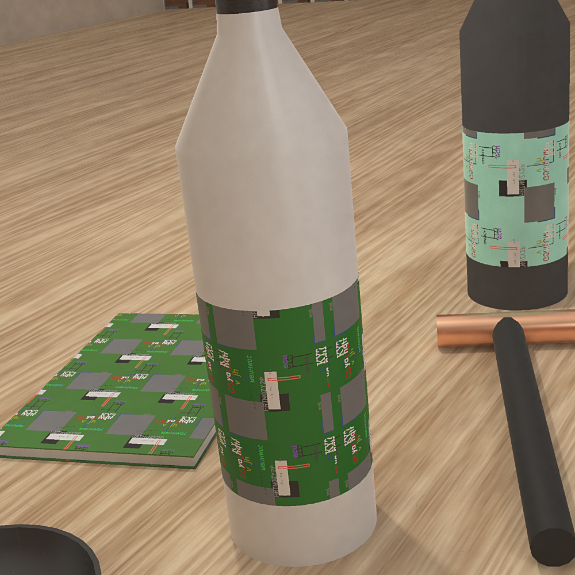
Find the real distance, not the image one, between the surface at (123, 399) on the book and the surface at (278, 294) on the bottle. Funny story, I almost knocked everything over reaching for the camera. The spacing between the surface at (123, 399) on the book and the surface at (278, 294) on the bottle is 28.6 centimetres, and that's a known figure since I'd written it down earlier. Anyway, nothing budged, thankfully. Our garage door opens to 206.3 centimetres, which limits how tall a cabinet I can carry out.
It comes to 28.6 centimetres.

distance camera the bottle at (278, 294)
The camera is 47.1 centimetres from the bottle at (278, 294).

